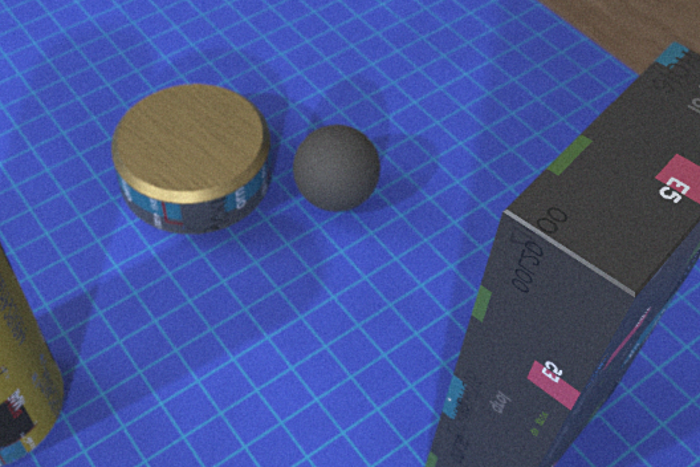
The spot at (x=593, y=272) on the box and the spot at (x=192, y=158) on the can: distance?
11 inches.

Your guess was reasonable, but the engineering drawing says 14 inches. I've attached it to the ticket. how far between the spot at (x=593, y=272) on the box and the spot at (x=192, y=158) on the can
14 inches.

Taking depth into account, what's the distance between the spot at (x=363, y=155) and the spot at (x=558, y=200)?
11 inches.

